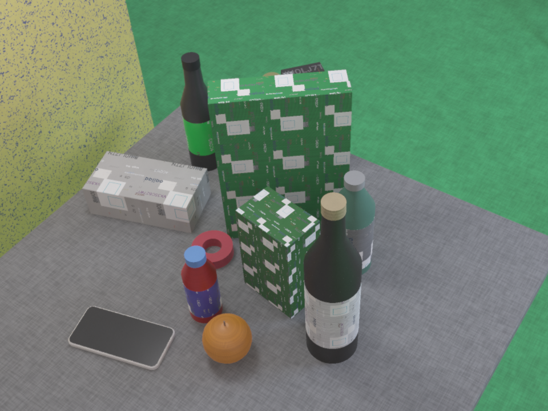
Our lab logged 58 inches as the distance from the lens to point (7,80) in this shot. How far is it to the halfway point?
29 inches
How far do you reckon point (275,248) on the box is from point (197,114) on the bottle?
15.2 inches
